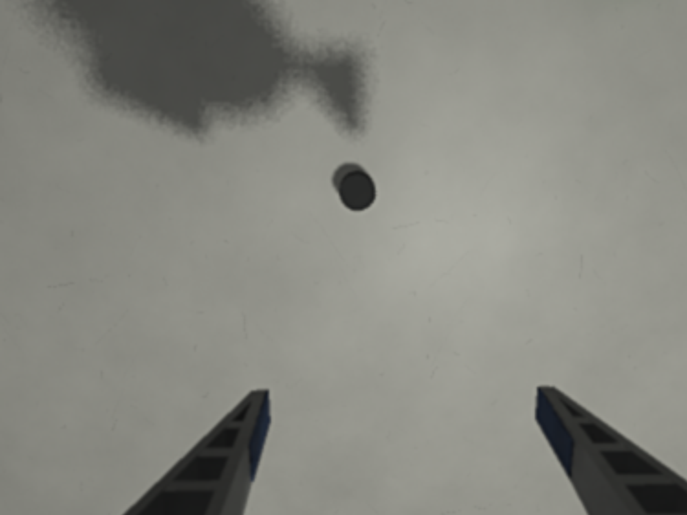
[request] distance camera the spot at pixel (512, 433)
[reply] Somewhere near 34.9 cm.
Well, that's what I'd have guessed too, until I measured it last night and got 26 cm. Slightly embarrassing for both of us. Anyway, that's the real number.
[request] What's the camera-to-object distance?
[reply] That's 26 cm.
